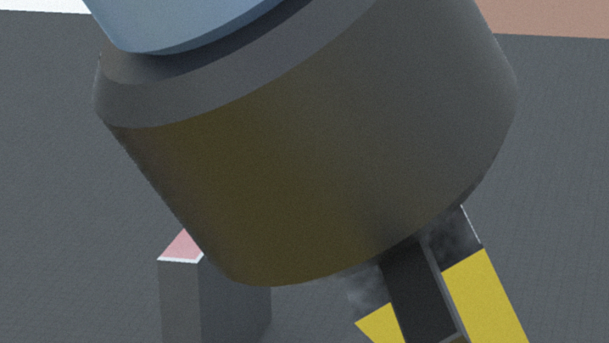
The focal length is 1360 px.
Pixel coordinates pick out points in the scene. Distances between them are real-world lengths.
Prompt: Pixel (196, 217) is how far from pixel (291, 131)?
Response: I get 2.8 centimeters.

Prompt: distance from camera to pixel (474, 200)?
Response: Somewhere near 329.2 centimeters.

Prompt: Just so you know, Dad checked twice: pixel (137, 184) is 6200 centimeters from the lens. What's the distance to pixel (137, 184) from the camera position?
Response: That 6200 centimeters doesn't fit this picture. I'd estimate 345.2 centimeters.

